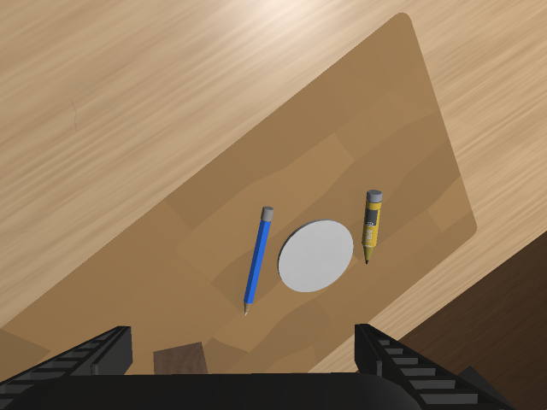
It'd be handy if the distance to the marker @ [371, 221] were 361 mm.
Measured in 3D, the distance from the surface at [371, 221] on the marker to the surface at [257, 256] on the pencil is 125 mm.
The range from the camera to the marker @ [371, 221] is 347 mm.
